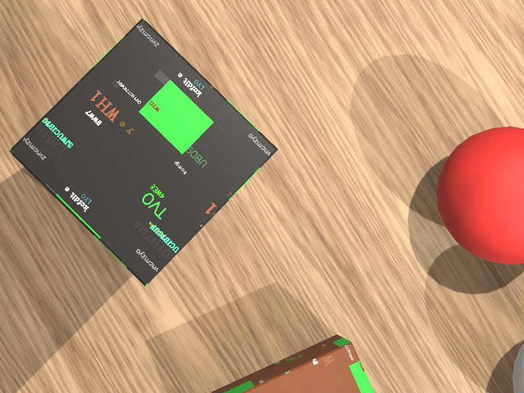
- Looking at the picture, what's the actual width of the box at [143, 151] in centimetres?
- roughly 6.7cm
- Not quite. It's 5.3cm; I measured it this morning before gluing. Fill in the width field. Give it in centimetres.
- 5.3cm
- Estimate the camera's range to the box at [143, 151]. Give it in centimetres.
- roughly 27cm
